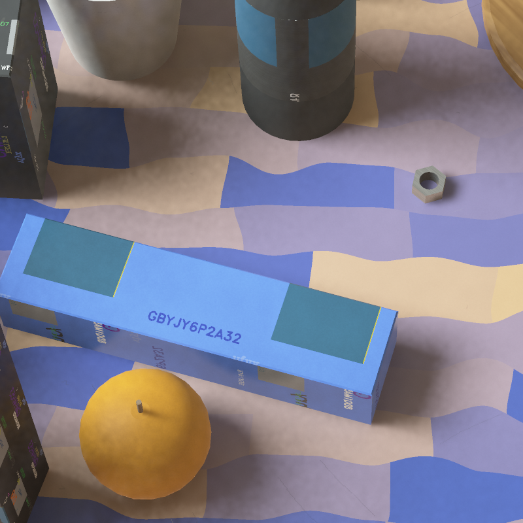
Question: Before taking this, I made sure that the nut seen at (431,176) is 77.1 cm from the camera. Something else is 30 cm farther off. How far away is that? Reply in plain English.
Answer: That would be 107.1 cm.

